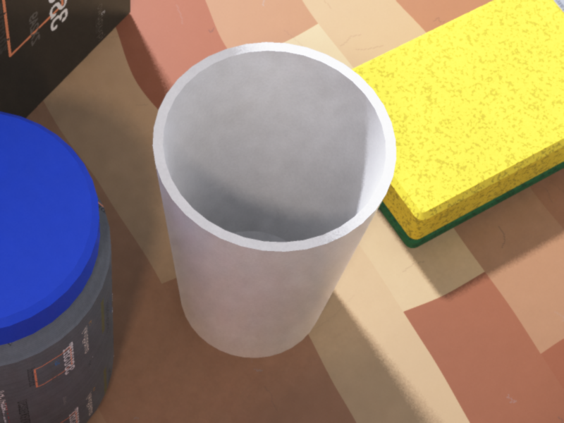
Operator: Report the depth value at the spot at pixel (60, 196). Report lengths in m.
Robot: roughly 0.435 m
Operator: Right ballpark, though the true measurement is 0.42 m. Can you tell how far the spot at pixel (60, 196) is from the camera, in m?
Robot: 0.42 m
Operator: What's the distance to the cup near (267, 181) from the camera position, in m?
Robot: roughly 0.508 m
